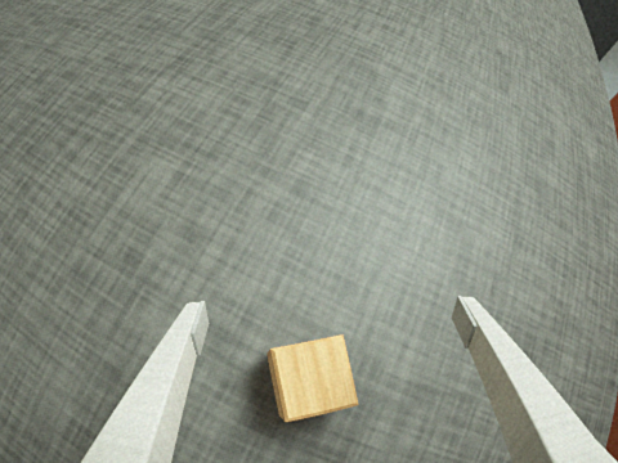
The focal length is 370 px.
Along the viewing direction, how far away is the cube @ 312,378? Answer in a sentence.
Its depth is about 12.5 cm.

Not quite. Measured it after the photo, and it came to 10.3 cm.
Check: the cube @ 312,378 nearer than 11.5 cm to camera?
yes

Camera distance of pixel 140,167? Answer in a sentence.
It's 14.5 cm away.

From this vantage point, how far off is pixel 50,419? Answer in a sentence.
That's 10 cm.

